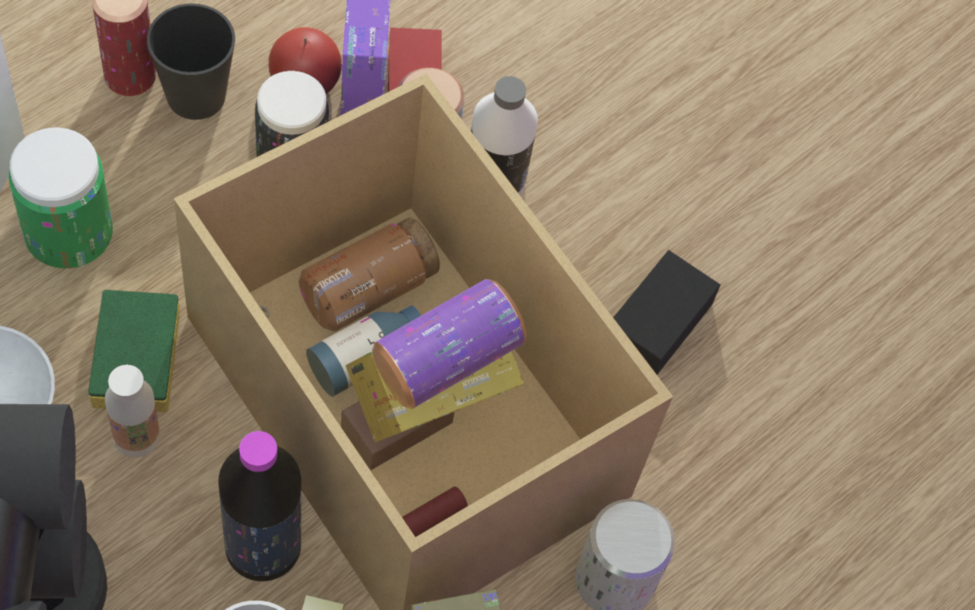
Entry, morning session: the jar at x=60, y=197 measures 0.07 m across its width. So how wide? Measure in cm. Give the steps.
True size ≈ 7.0 cm (from the question)
Answer: 7.0 cm
